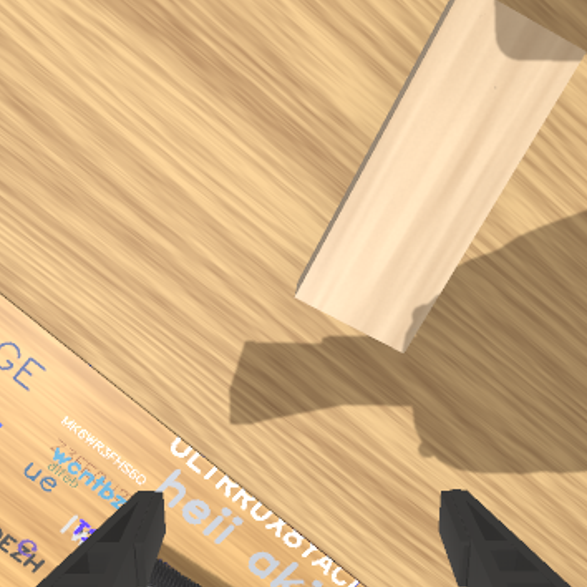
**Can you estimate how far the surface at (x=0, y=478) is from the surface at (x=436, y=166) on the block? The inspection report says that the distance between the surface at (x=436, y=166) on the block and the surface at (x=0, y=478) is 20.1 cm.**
20.1 cm.

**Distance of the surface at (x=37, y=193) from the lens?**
19.2 cm.

